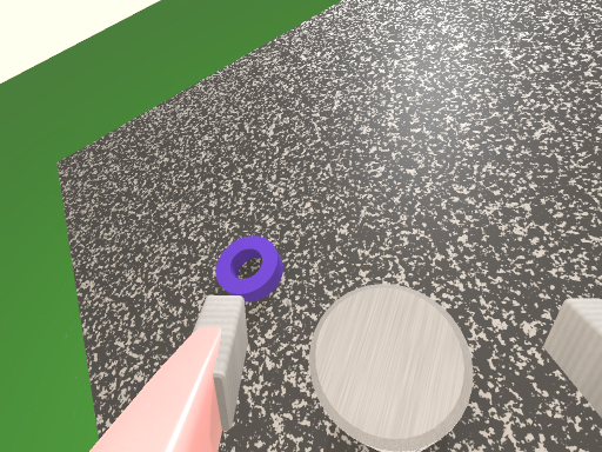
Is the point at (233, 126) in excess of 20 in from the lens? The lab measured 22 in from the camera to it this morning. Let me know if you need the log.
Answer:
yes
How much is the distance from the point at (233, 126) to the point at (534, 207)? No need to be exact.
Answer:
17 in
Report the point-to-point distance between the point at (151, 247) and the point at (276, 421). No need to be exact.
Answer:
11 in
